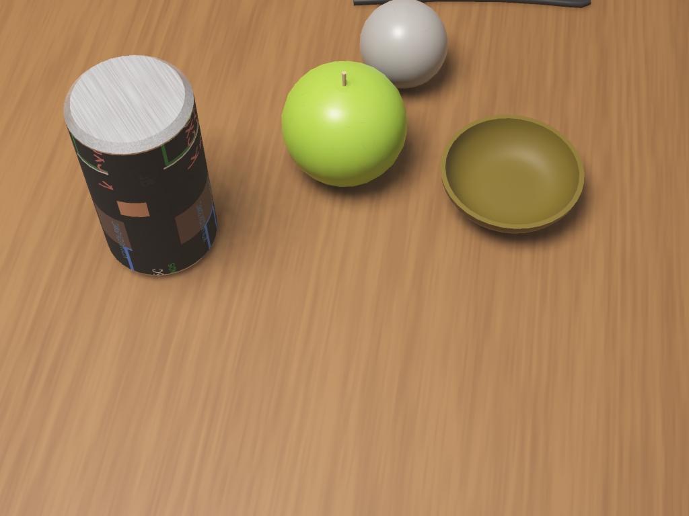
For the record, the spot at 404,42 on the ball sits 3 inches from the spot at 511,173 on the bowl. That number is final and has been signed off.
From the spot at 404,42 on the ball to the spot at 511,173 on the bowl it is 3 inches.
